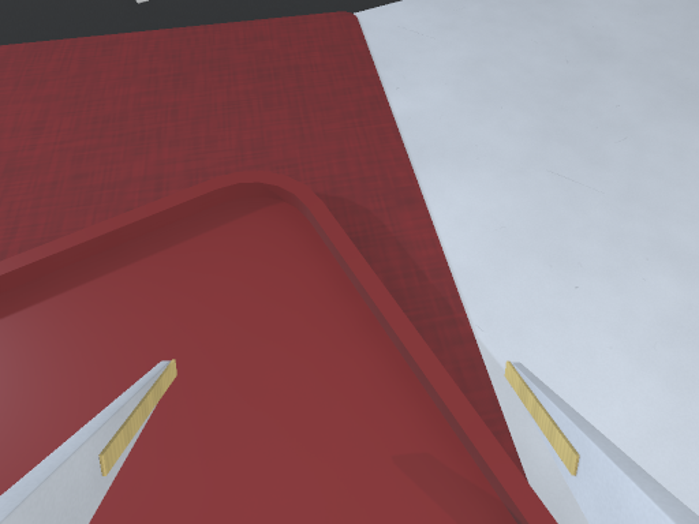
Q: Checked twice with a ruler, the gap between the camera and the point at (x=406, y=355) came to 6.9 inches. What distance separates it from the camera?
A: 6.9 inches
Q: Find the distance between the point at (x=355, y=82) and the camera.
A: about 11.3 inches
